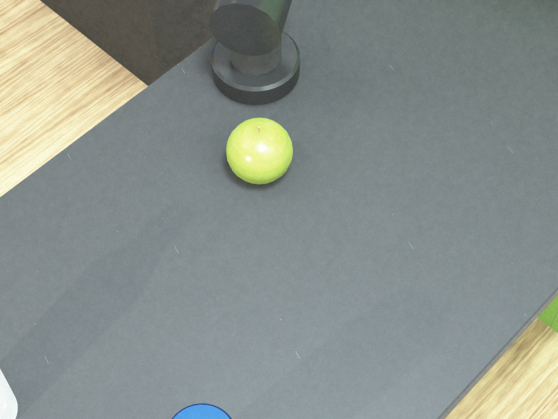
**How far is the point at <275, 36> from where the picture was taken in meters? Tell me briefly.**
1.21 meters.

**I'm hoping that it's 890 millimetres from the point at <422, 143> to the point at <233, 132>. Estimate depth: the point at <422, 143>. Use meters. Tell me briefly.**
I'd say 1.28 meters.

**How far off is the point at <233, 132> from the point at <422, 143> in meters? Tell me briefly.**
Straight line: 0.24 meters.

